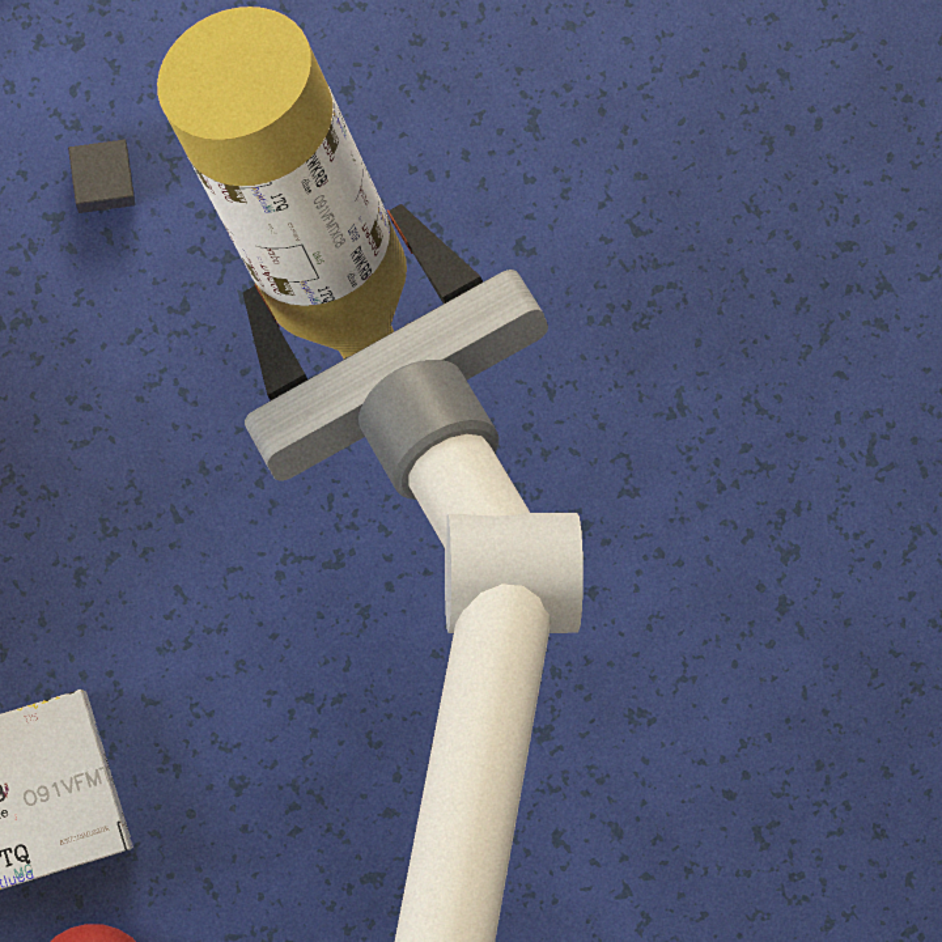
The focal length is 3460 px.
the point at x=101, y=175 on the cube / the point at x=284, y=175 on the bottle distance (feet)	1.1
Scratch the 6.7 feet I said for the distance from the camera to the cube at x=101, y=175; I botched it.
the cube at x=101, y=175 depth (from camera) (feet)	6.5
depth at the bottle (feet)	5.4
